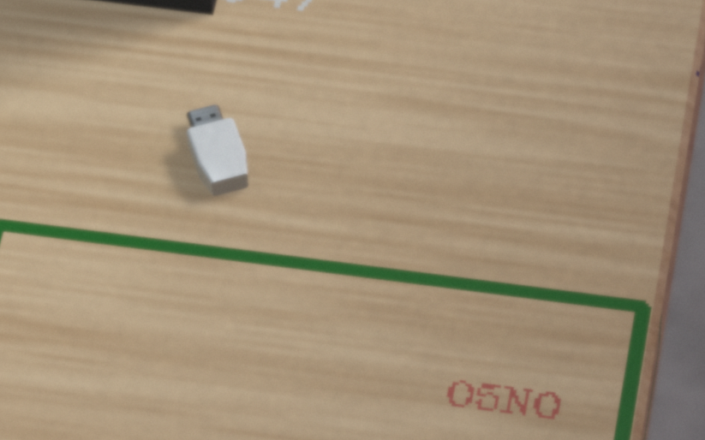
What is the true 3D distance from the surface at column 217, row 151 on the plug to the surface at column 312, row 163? 2.4 cm.
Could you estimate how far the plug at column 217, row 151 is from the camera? 96.6 cm.
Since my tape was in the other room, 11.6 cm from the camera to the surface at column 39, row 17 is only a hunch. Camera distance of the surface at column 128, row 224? 96.3 cm.
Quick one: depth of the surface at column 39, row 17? 100.3 cm.
